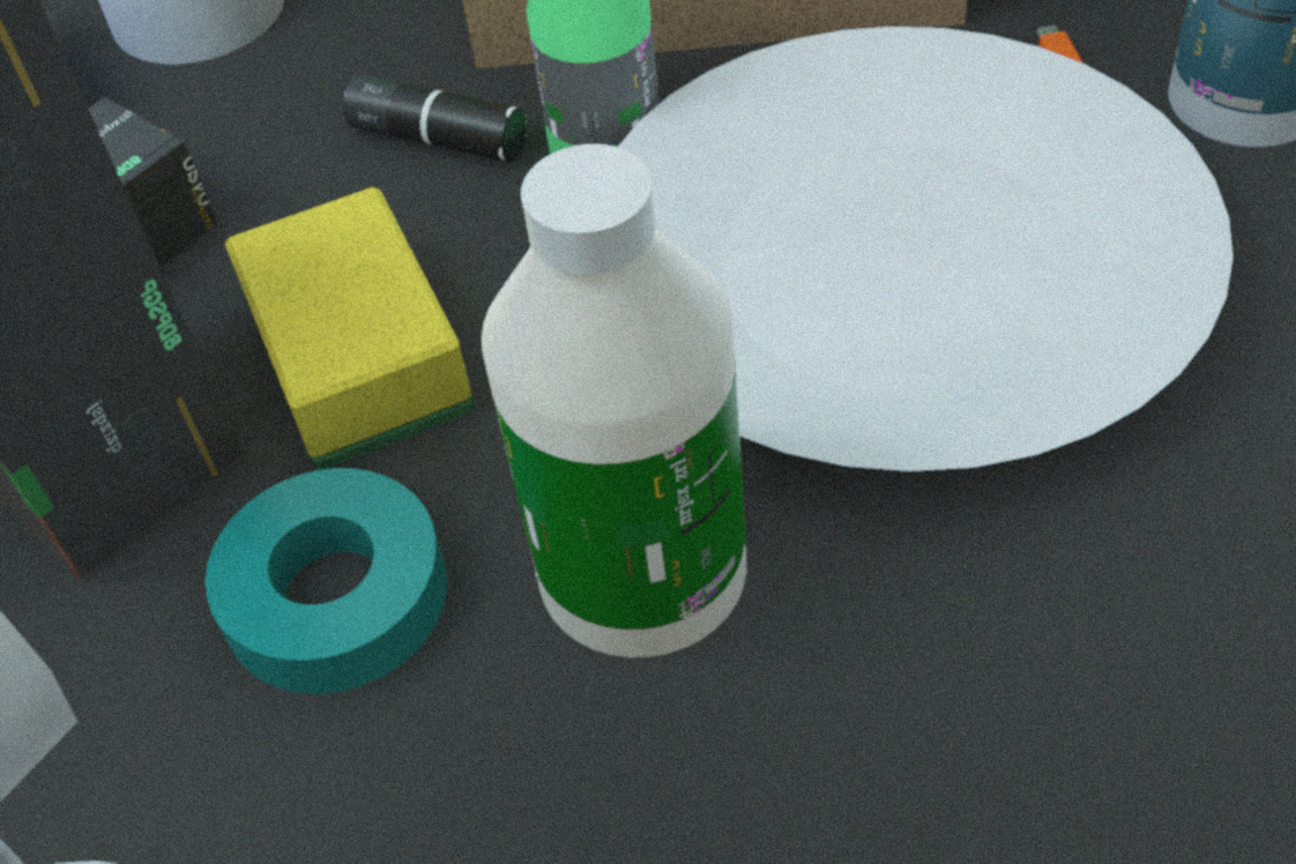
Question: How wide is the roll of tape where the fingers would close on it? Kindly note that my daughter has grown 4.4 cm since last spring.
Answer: 6.7 cm

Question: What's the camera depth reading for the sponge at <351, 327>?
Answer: 50.1 cm

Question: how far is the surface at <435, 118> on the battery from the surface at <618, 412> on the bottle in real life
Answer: 26 cm

